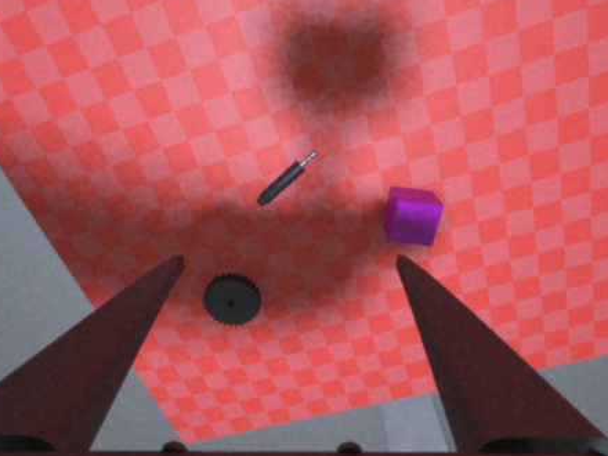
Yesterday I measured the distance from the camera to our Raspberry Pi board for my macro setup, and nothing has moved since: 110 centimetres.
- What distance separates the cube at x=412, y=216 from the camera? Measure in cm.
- 25.1 centimetres
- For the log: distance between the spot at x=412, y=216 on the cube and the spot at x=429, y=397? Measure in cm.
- 108.9 centimetres
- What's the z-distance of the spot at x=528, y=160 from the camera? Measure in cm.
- 26.3 centimetres
